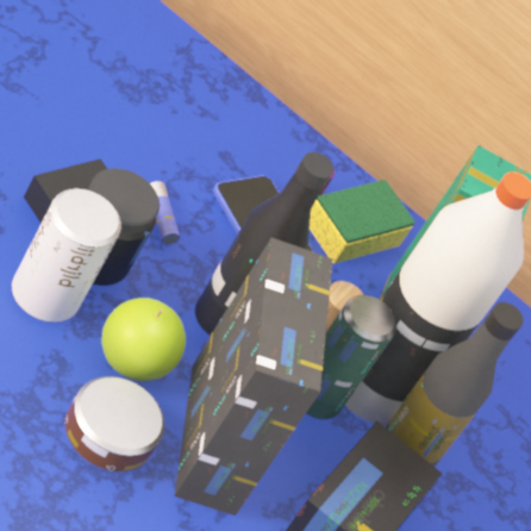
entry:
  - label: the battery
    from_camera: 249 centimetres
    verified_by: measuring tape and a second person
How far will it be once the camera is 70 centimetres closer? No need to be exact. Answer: It works out to 179 centimetres.
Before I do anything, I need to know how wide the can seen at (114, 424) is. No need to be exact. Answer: 8 centimetres
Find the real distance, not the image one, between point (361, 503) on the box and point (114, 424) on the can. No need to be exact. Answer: Straight line: 23 centimetres.
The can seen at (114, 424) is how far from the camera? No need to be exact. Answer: 228 centimetres from the camera.
